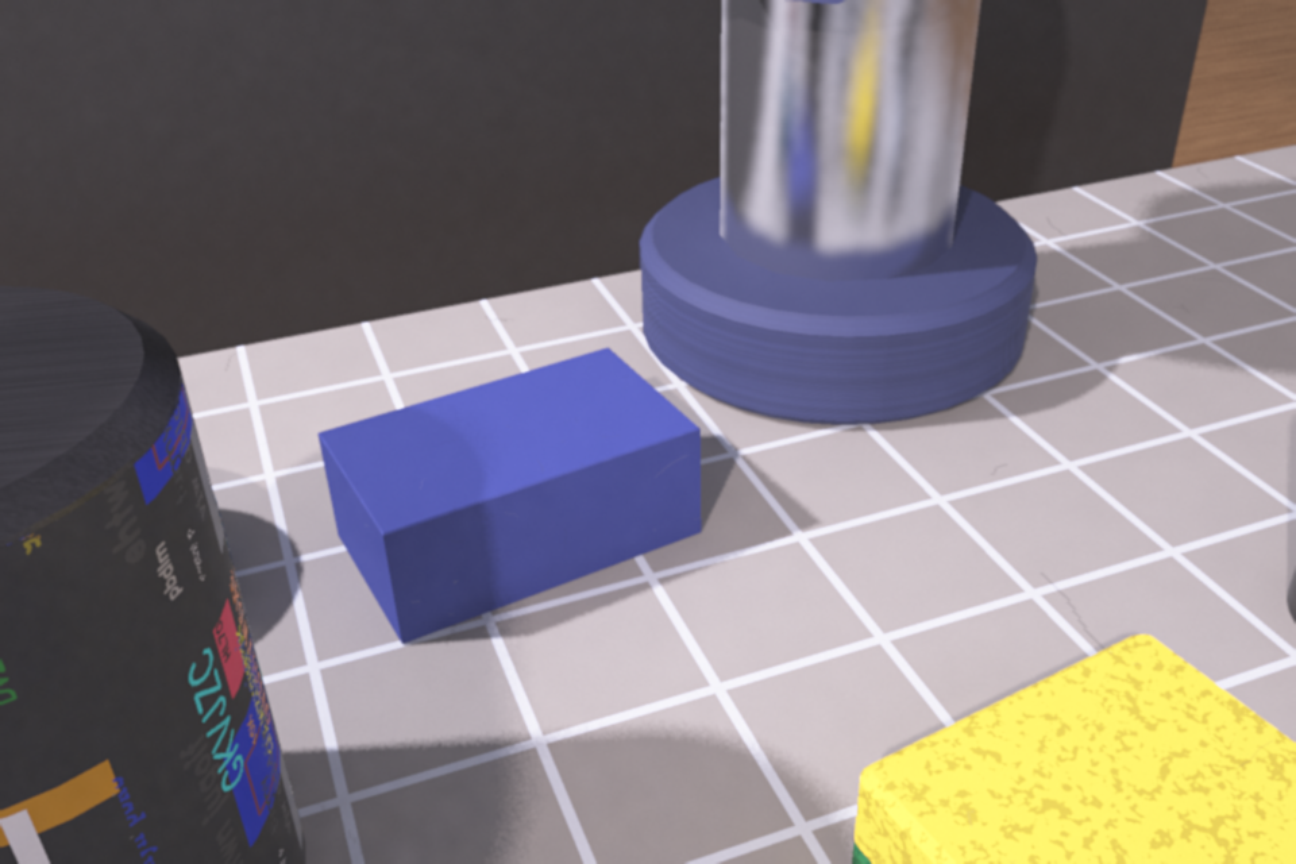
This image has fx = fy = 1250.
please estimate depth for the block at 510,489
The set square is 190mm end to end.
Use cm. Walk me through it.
Physical span ~ 9.0 cm
Edge pixels: (343, 543), (699, 438)
Apparent span = sqrt((699 - 343)**2 + (543 - 438)**2) = 371 px
Distance = focal length * physical span / apparent span = 1250 * 9.0 / 371 = 30.3 cm
